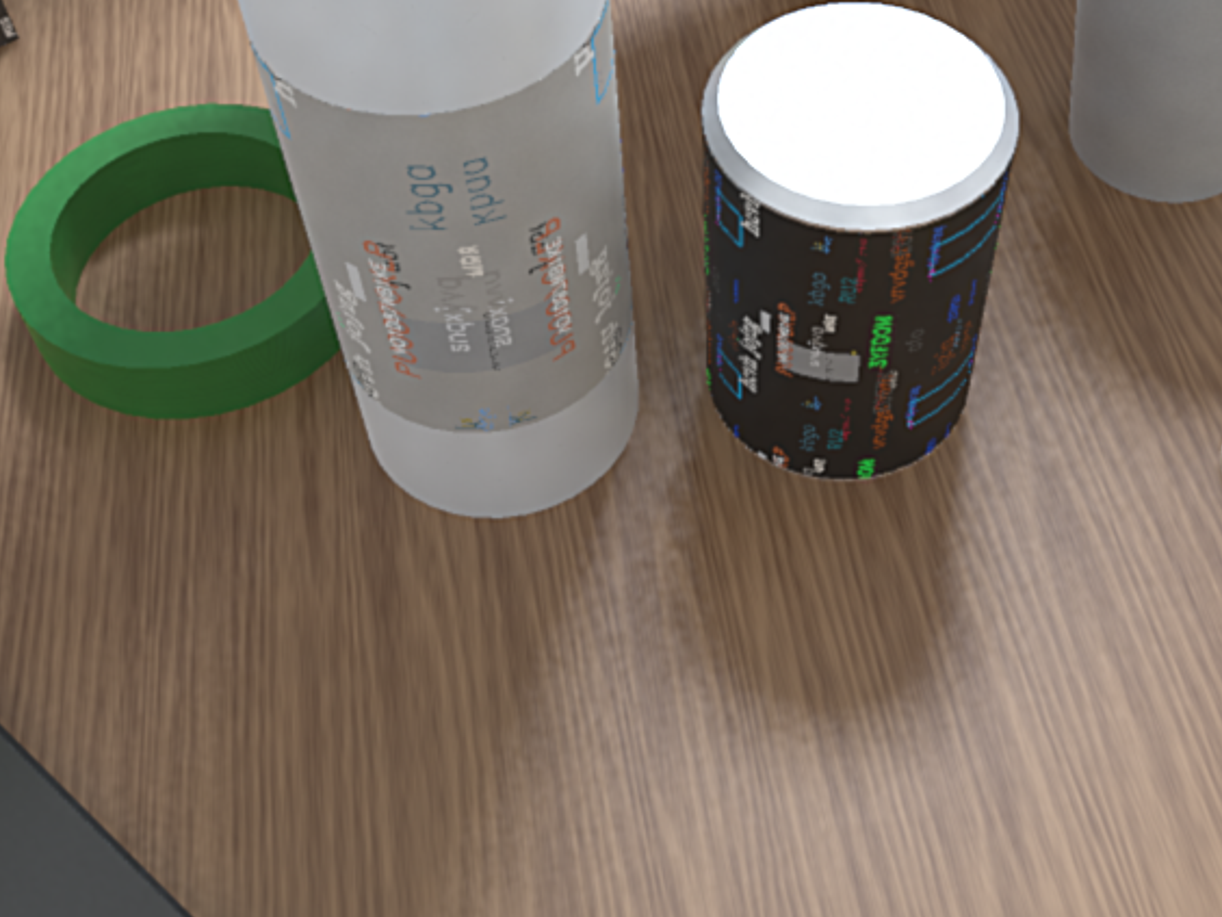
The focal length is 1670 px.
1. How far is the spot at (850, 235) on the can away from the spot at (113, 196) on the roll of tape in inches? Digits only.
9.9
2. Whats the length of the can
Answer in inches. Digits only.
4.9
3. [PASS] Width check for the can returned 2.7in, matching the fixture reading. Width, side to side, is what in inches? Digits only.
2.7
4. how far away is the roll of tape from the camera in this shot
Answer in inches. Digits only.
19.4
